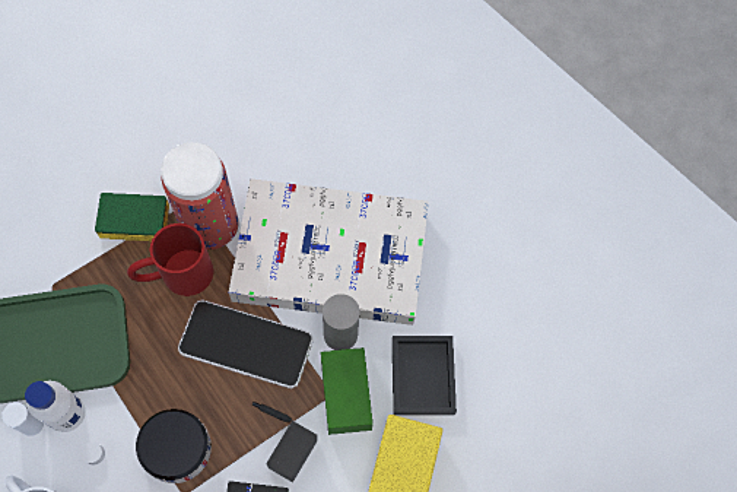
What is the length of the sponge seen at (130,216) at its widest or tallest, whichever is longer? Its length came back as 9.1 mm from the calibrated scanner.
I think there's been a mix-up: it looks like 9.1 cm, not 9.1 mm.
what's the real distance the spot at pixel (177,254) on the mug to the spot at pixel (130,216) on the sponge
It comes to 7.7 cm.
